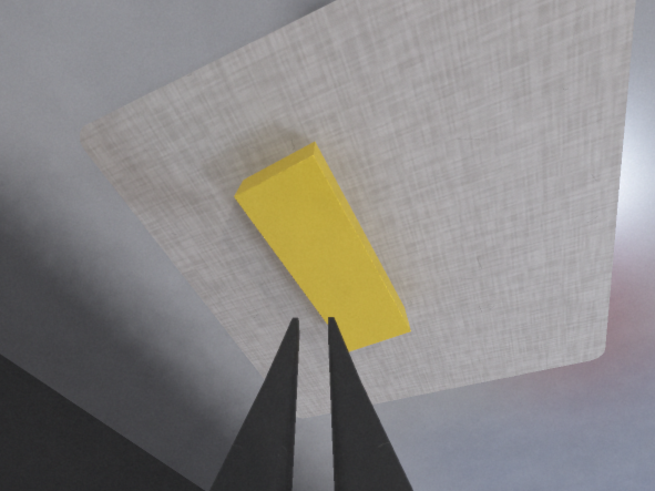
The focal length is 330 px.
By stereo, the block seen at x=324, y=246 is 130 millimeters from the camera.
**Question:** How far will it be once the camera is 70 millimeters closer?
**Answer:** 60 millimeters

